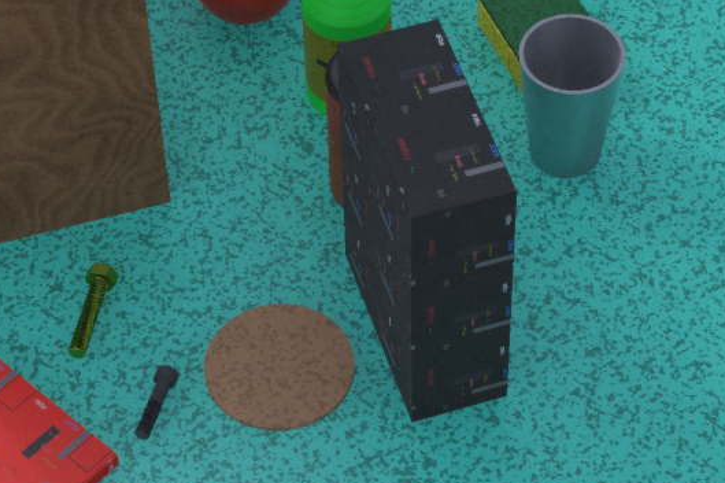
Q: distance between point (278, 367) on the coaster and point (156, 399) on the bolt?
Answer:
~0.09m
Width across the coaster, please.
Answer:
~0.1m
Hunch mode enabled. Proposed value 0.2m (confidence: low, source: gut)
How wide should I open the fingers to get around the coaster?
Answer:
~0.1m
